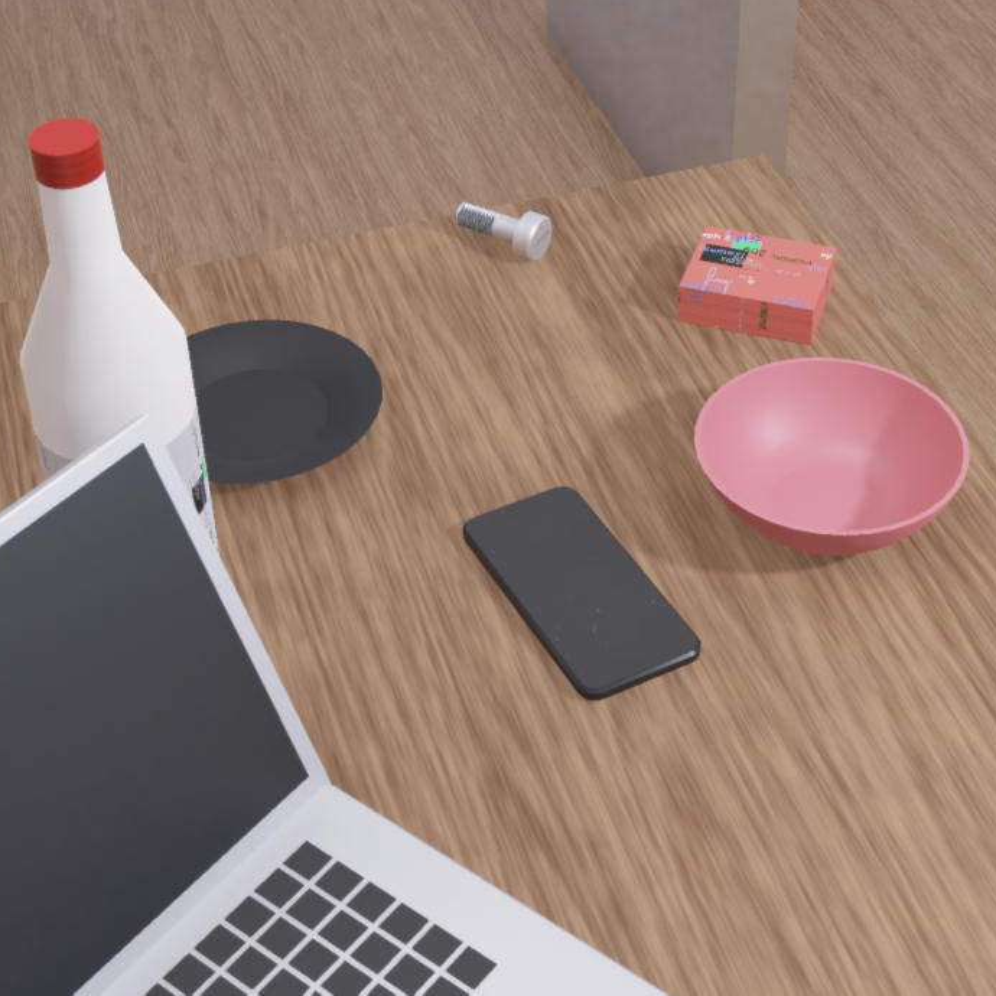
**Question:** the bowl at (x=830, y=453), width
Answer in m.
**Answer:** Something like 0.144 metres.

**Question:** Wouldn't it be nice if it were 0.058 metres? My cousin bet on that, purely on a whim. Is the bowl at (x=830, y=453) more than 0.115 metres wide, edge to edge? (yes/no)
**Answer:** yes

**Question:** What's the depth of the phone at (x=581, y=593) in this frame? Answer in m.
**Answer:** 1.062 metres.

